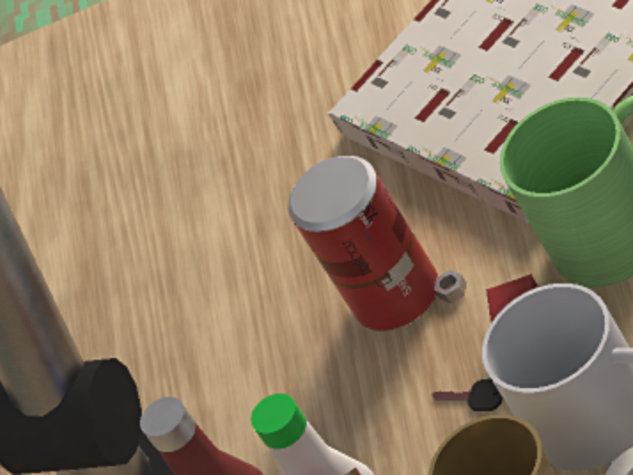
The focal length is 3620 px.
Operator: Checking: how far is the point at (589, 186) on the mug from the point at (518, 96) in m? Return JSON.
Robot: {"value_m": 0.2}
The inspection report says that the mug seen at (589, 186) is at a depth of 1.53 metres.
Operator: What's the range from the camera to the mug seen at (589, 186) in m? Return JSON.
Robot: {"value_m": 1.53}
